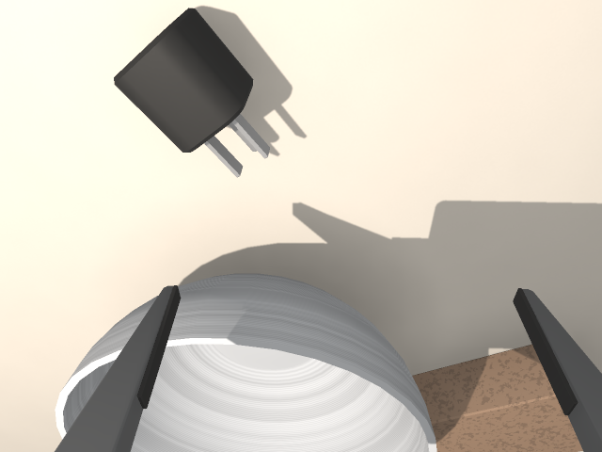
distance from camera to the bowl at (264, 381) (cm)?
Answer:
26.2
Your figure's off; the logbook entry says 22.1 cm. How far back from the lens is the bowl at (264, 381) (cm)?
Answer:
22.1
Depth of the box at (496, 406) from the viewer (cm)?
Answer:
18.7
